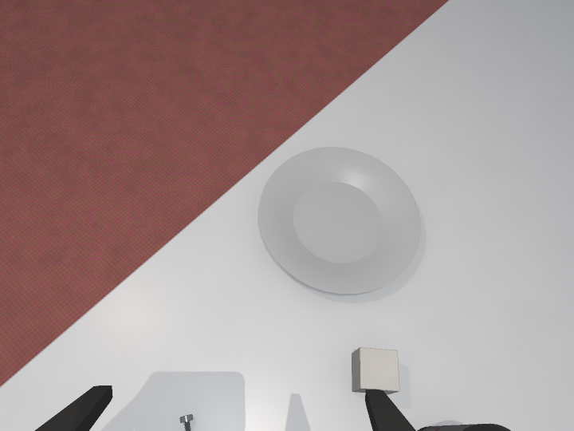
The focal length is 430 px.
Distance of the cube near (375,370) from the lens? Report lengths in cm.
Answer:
About 39 centimetres.
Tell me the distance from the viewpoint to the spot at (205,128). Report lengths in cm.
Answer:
About 131.1 centimetres.
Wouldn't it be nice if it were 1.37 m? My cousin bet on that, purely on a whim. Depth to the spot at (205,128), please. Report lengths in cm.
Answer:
About 131.1 centimetres.
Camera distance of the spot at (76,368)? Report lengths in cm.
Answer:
About 40.1 centimetres.
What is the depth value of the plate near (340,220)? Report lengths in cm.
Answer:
About 49.1 centimetres.
